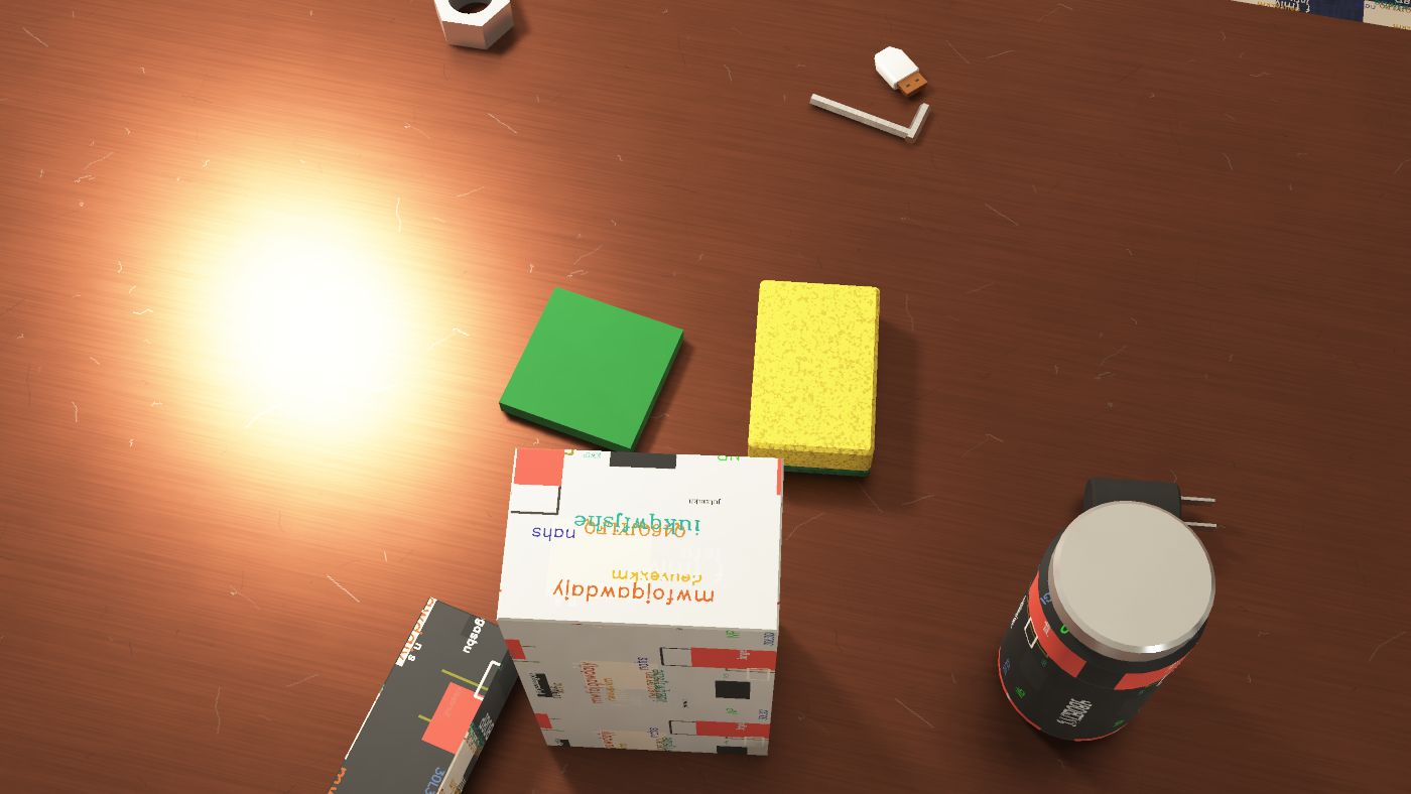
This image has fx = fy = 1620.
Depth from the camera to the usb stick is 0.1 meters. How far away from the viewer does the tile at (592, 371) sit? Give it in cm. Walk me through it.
True size ~ 7.0 cm
Edge pixels: (526, 346), (658, 393)
Apparent size = sqrt((658 - 526)**2 + (393 - 346)**2) = 140 px
Distance = focal length * true size / apparent size = 1620 * 7.0 / 140 = 81.0 cm
